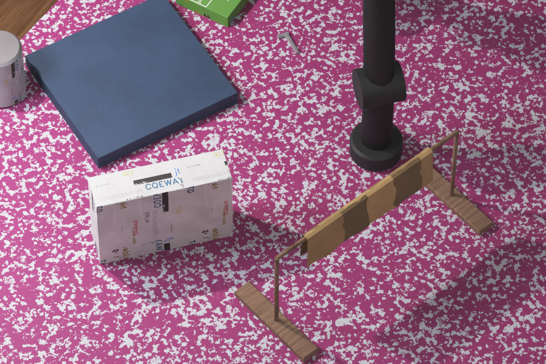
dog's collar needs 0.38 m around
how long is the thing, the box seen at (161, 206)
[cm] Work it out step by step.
Depth ≈ 458.3 cm
Edges: (90, 221), (232, 191)
Size in the image = √((232 - 90)² + (221 - 191)²) = 145 px
Focal length ≈ 3060 px
True size = depth × size in the image / focal length = 458.3 × 145 / 3060 = 21.7 cm
